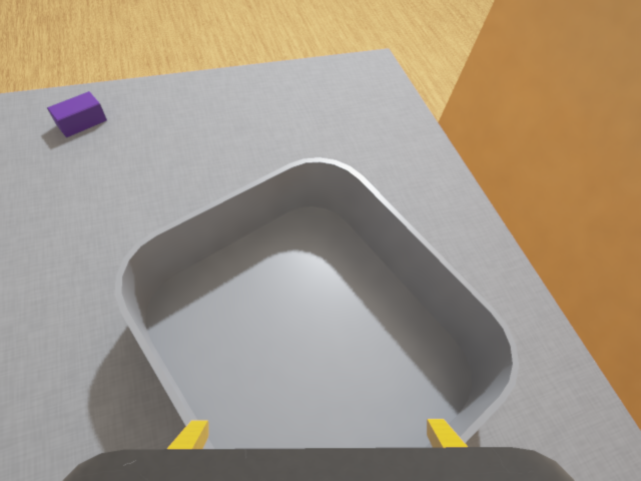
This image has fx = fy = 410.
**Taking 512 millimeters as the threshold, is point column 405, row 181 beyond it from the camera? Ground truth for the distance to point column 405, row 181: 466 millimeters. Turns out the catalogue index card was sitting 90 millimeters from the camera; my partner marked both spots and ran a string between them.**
Nope

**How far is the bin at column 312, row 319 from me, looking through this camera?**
367 millimeters

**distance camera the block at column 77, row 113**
433 millimeters

